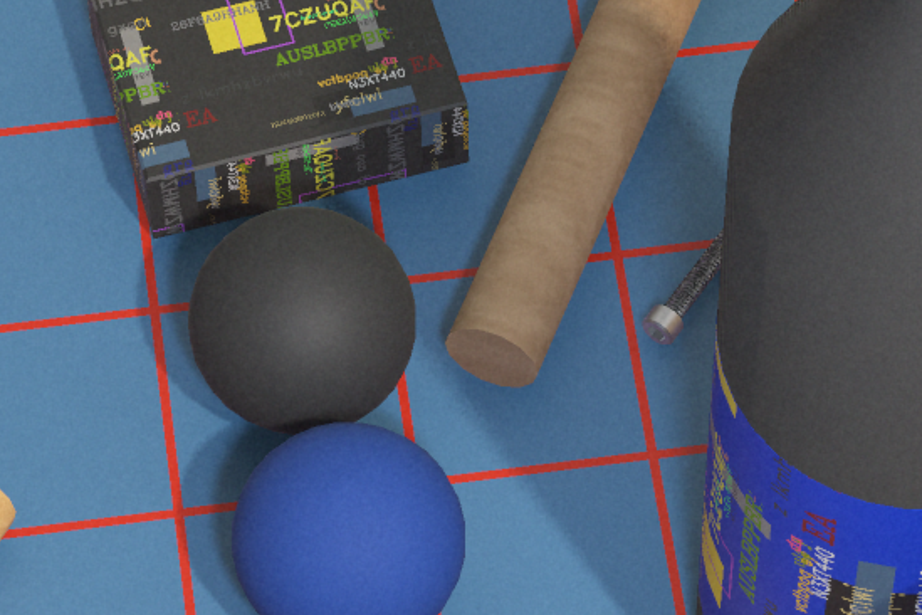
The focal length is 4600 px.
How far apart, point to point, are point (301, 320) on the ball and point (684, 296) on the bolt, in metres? 0.111 metres
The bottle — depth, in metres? 0.91 metres
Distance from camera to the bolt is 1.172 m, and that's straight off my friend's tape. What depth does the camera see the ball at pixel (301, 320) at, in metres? 1.115 metres
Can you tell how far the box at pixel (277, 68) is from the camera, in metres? 1.181 metres
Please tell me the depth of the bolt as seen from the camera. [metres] 1.172 metres
